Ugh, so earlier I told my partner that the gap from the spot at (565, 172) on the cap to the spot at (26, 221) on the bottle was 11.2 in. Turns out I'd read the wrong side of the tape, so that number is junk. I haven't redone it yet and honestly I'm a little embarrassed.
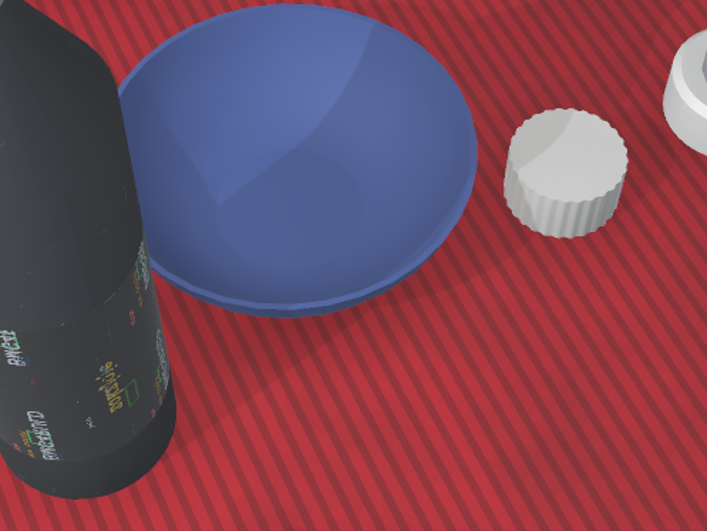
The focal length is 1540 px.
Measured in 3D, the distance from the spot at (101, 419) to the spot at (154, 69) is 8.4 in.
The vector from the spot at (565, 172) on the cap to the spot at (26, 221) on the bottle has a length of 13.2 in.
